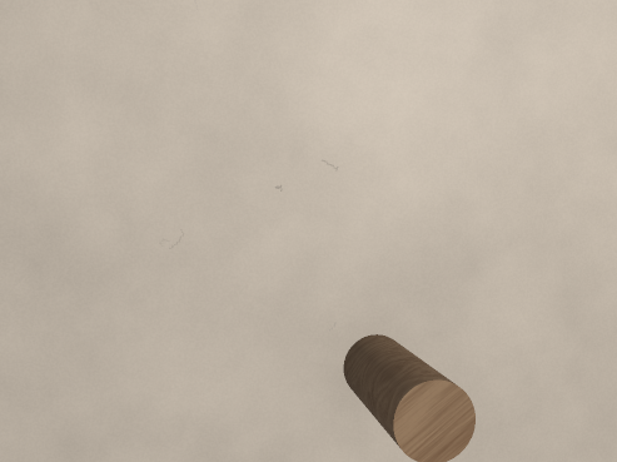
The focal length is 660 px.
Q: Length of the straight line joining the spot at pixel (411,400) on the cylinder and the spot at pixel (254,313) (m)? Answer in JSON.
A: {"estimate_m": 0.073}
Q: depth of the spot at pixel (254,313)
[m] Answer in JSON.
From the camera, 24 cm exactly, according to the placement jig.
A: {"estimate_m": 0.24}
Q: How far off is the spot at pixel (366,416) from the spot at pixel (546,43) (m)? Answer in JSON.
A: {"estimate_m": 0.156}
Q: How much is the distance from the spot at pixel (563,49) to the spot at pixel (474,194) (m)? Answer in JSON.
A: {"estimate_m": 0.065}
